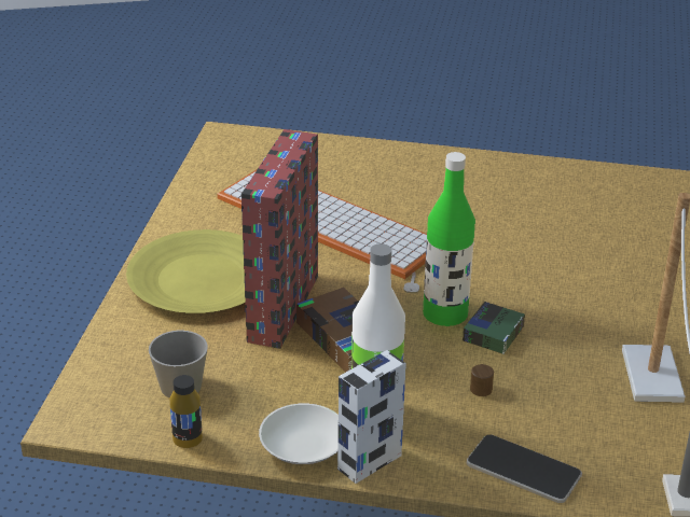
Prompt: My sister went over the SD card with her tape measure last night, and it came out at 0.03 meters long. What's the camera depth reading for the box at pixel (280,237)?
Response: 2.05 meters, roughly.

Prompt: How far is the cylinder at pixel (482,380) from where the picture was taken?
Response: It's roughly 2.05 meters from the lens.

